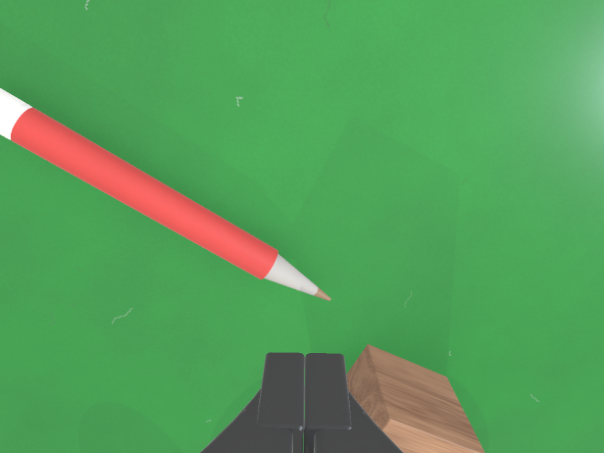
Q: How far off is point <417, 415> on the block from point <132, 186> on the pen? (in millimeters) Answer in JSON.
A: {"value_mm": 108}
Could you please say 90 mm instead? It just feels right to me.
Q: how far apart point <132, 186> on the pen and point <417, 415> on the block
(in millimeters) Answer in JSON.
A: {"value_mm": 108}
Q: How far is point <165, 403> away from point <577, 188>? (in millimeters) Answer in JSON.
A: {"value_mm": 162}
